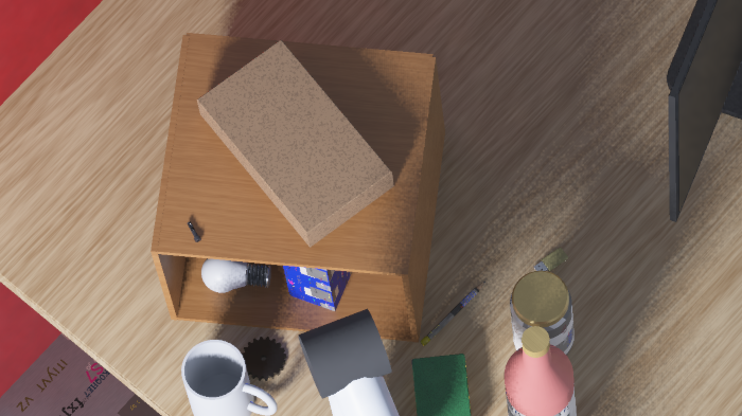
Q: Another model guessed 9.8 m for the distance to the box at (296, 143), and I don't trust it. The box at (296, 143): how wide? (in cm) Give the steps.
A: Distance ≈ 512.8 cm
Edges: (253, 177), (337, 108)
Size in the image = √((337 − 253)² + (177 − 108)²) = 109 px
Focal length ≈ 4660 px
Actual size = distance × size in the image ÷ focal length = 512.8 × 109 ÷ 4660 = 12.0 cm
